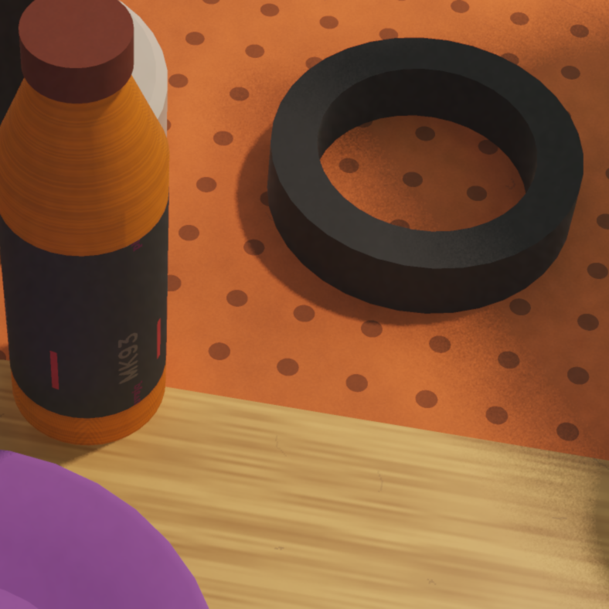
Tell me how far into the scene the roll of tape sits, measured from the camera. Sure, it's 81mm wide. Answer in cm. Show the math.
Actual size = 8.1 cm, as given
Endpoints: (269, 159), (579, 191)
Size in the image = √((579 − 269)² + (191 − 159)²) = 312 px
Focal length ≈ 1950 px
Distance = focal length × actual size / size in the image = 1950 × 8.1 / 312 = 50.6 cm
